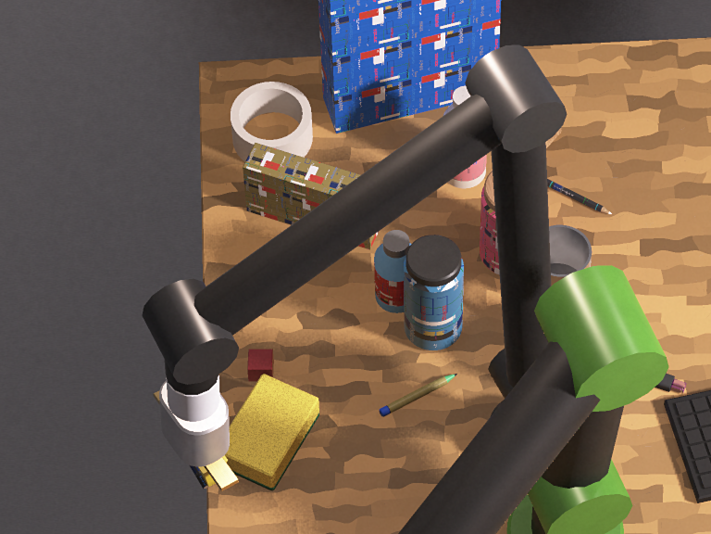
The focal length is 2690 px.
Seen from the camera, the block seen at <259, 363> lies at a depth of 3.1 m.
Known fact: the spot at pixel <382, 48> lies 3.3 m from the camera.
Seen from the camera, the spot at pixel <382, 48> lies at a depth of 3.3 m.
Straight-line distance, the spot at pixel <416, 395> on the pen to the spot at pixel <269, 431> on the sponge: 0.2 m.
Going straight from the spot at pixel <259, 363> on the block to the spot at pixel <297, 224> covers 0.6 m.
